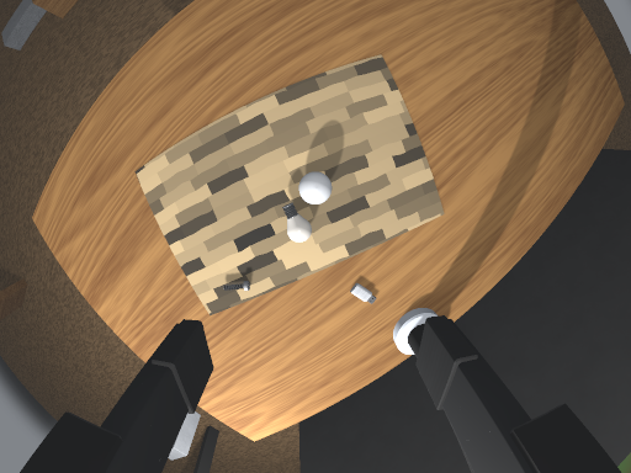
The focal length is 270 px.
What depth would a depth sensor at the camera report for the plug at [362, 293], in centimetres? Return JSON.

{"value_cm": 39.6}

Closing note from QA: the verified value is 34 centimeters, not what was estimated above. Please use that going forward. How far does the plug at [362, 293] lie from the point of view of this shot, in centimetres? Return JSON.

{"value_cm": 34}

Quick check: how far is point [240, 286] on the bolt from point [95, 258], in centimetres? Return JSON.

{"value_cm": 24.9}

